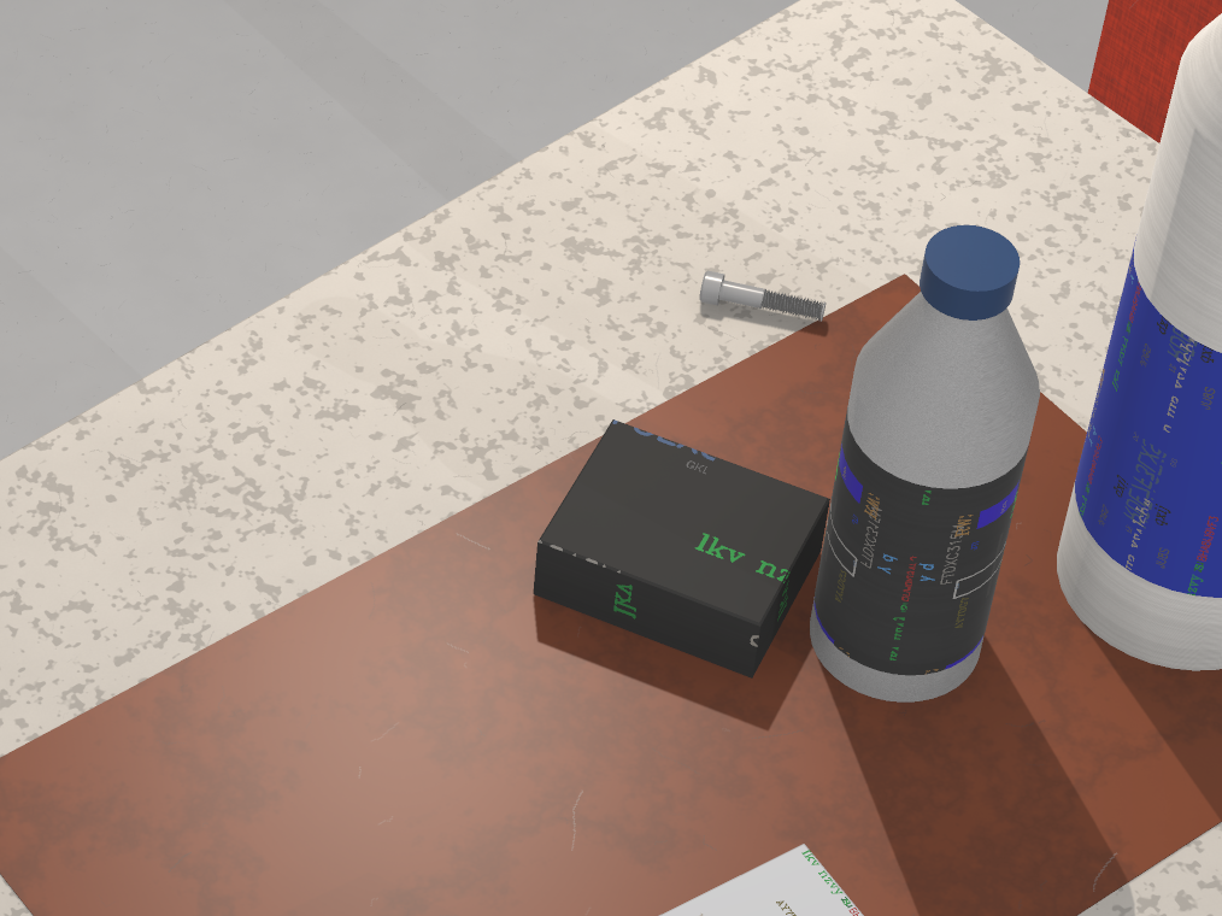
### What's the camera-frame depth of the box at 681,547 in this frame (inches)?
49.4 in

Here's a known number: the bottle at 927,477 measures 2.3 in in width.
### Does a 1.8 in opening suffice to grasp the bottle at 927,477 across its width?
Nope

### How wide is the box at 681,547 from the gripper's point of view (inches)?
3.4 in

